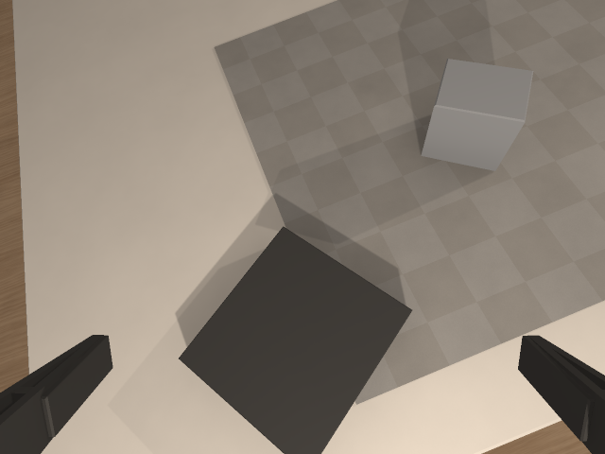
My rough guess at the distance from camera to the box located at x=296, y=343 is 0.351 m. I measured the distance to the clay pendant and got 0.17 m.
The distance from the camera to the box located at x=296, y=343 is 0.262 m.
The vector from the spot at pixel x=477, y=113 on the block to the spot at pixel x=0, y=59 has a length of 2.299 m.
